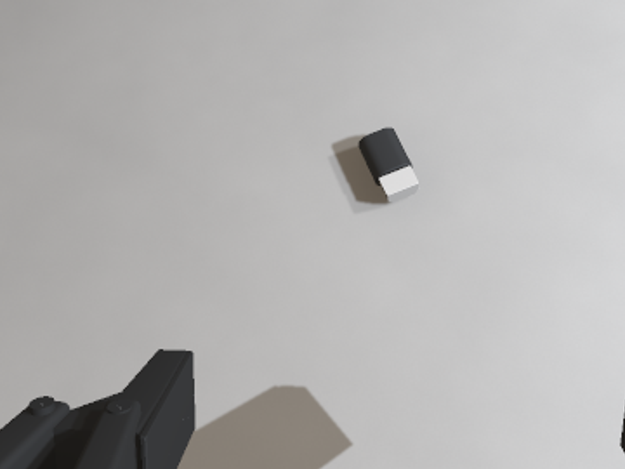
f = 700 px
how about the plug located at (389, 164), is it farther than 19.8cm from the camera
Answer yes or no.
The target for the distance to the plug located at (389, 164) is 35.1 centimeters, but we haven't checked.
Yes
